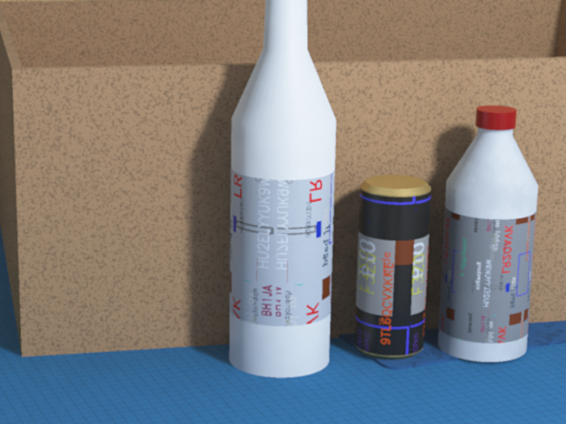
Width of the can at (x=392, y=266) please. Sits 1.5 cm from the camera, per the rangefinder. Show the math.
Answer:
1.5 cm can't be right, so I'll go by the picture.
Depth ≈ 109.0 cm
Edges: (357, 265), (426, 268)
Size in pixels = √((426 − 357)² + (268 − 265)²) = 69 px
Focal length ≈ 1450 px
True size = depth × size in pixels ÷ focal length = 109.0 × 69 ÷ 1450 = 5.2 cm
